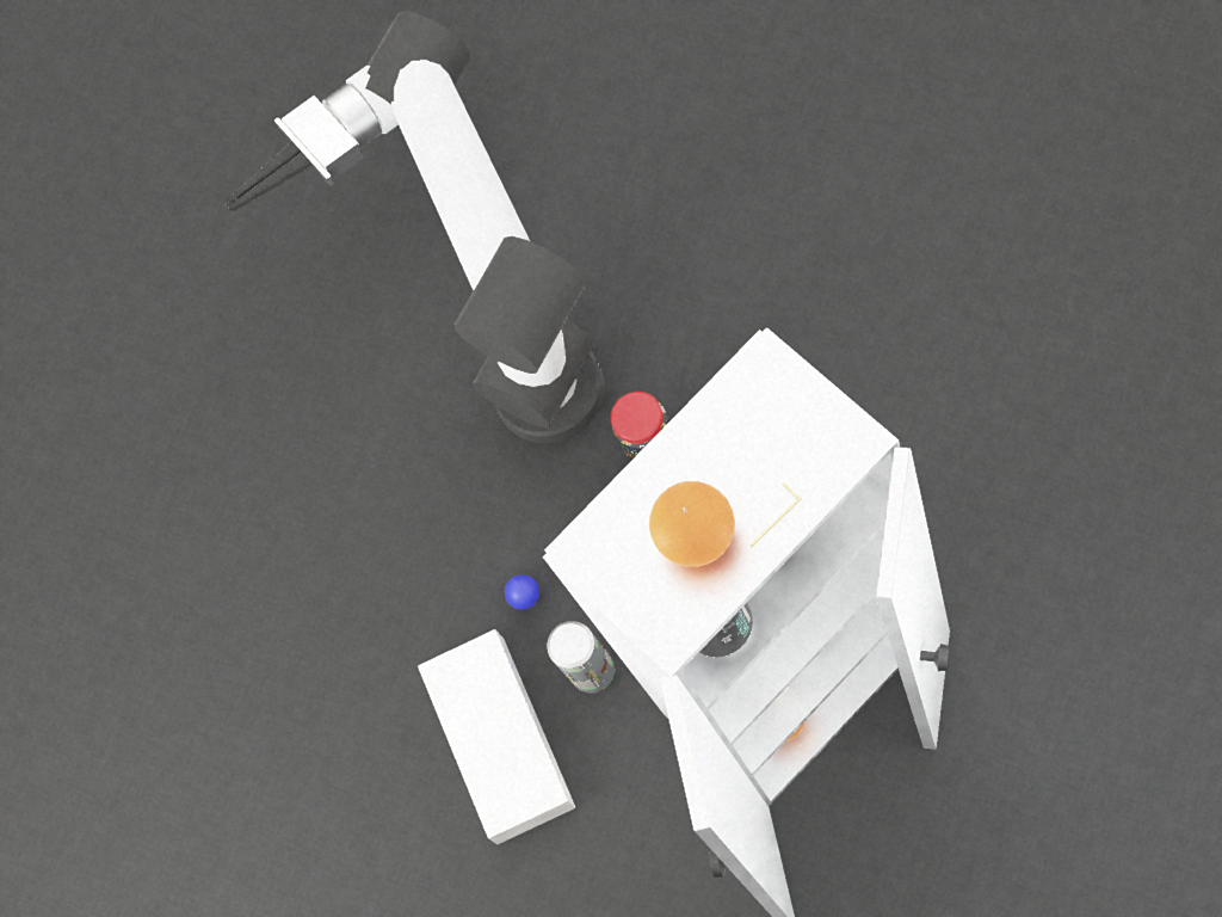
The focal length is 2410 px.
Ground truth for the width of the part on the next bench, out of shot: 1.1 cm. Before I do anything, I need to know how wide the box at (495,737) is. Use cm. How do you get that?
Depth ≈ 273.5 cm
Edges: (455, 754), (537, 719)
Apparent size = sqrt((537 - 455)^2 + (754 - 719)^2) = 89 px
Actual size = depth * apparent size / focal length = 273.5 * 89 / 2410 = 10.1 cm
